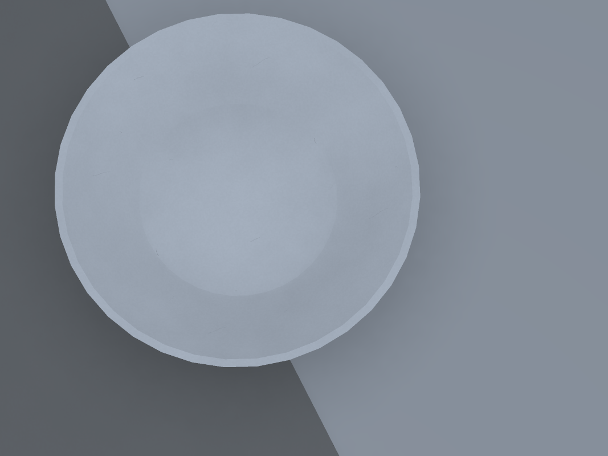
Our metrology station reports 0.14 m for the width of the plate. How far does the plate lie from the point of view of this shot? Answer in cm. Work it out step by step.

Physical size = 14.0 cm (as stated)
Opposite edges: (54, 190), (419, 190)
Apparent size = 419 − 54 = 365 px
Focal length ≈ 1790 px
Distance from the camera = focal length × physical size ÷ apparent size = 1790 × 14.0 ÷ 365 = 68.7 cm
